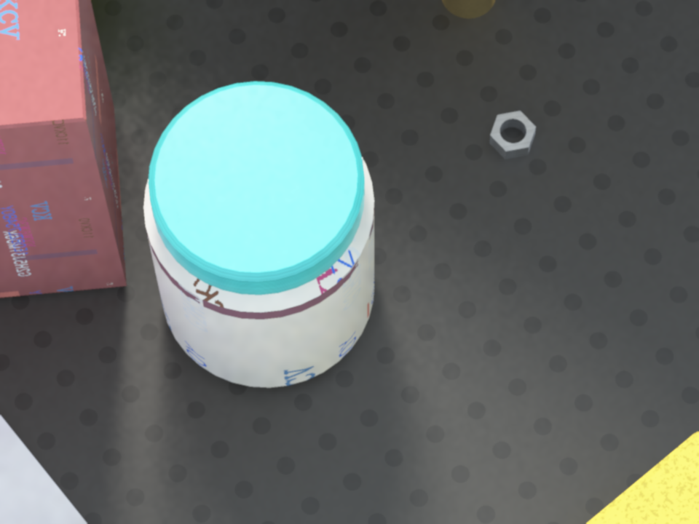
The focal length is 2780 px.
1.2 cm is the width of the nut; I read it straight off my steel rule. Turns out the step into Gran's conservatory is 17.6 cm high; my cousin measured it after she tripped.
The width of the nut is 1.2 cm.
